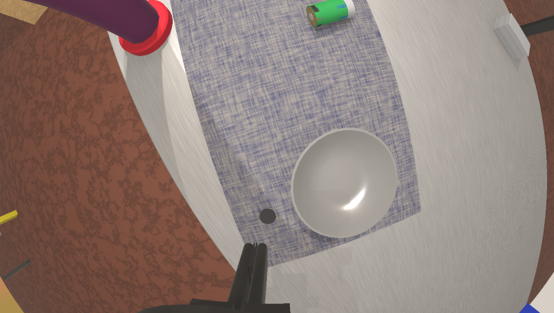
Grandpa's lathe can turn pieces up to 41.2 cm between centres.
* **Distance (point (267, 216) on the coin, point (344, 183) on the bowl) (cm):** 11.9
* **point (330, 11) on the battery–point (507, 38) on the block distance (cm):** 44.1
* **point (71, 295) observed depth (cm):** 112.8
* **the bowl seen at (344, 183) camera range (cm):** 31.4
